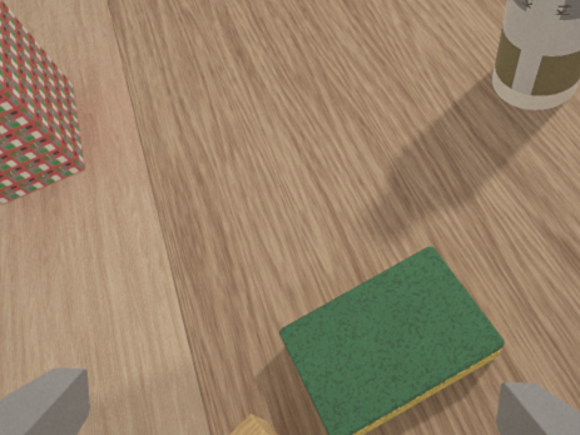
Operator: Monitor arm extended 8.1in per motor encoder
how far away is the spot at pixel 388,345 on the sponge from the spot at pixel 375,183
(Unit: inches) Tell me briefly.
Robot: Roughly 5in.
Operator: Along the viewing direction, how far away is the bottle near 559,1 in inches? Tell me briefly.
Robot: The bottle near 559,1 sits about 11.1in away.
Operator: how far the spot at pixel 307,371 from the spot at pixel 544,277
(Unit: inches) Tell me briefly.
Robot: They're about 6.1in apart.
